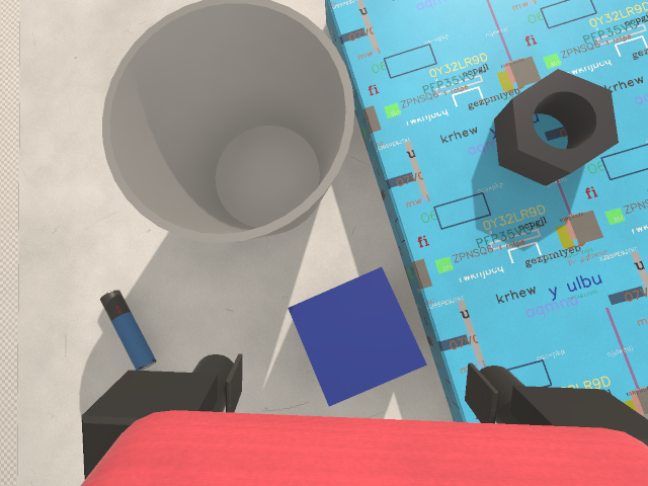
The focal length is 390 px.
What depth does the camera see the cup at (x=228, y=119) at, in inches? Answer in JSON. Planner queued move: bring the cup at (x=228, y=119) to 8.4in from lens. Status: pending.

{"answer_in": 7.8}

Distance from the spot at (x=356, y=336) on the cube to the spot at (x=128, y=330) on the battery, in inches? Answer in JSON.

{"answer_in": 4.8}

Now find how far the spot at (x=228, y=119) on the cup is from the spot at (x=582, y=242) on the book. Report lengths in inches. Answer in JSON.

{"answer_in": 6.9}

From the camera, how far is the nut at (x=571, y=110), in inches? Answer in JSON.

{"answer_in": 6.8}

